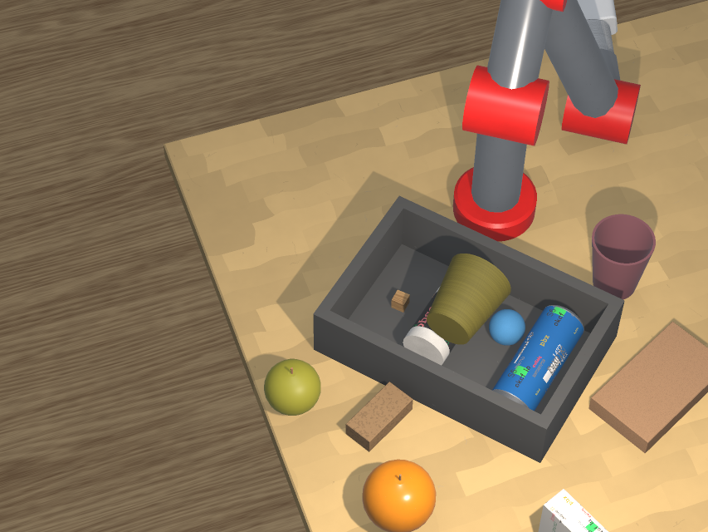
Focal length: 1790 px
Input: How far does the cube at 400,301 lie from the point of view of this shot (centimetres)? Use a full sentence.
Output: In camera coordinates, the cube at 400,301 has a depth of 213 centimeters.
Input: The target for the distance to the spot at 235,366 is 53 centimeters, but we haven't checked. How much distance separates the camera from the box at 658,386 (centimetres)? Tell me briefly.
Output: The box at 658,386 sits 206 centimeters from the camera.
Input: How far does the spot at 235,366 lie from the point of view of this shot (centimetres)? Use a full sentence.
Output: Measured from the camera, the spot at 235,366 is 319 centimeters away.
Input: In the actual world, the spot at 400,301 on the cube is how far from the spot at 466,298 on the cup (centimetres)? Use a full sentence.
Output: Going straight from the spot at 400,301 on the cube to the spot at 466,298 on the cup covers 14 centimeters.
